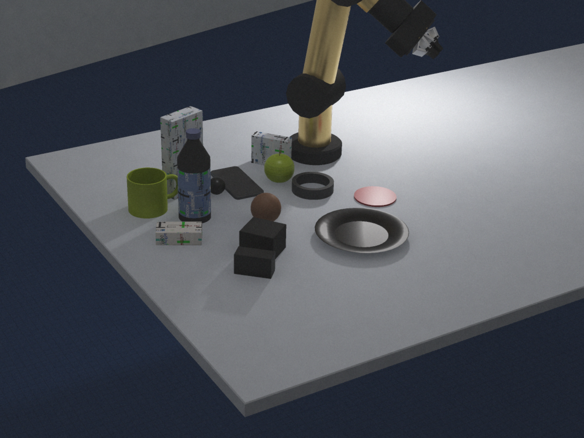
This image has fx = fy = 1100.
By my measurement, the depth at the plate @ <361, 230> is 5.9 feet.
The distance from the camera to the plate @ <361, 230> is 5.9 feet.
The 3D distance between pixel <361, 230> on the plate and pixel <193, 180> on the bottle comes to 0.9 feet.
